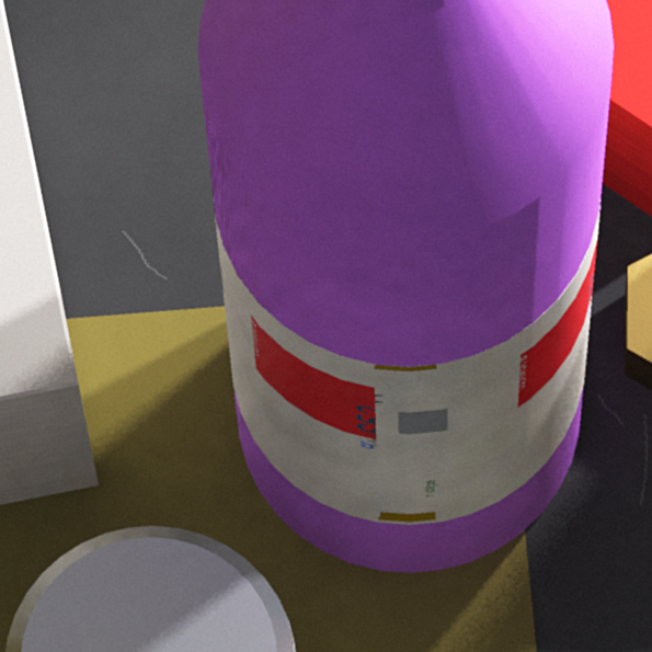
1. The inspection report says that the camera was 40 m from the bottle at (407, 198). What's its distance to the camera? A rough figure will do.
Roughly 40 inches. The 40 m figure must have the wrong number or unit.
